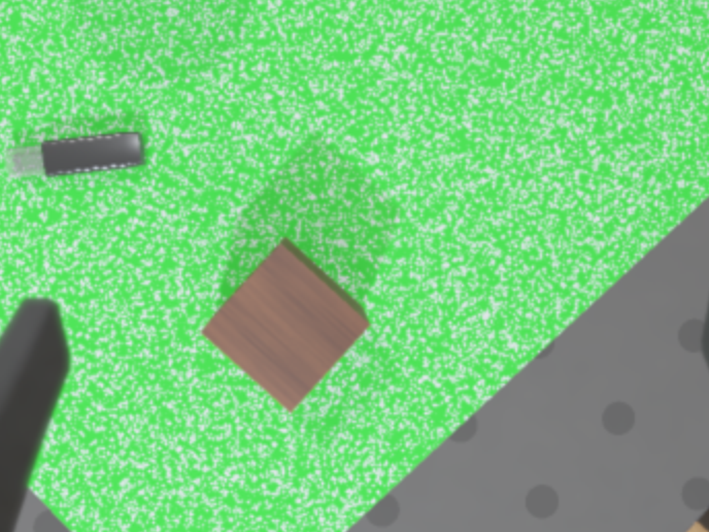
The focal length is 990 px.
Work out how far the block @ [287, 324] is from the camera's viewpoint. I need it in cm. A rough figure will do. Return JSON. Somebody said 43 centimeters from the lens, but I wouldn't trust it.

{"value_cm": 37}

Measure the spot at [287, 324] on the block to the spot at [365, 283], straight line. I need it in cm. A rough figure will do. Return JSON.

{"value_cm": 6}

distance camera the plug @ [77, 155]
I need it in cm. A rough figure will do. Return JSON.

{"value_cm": 40}

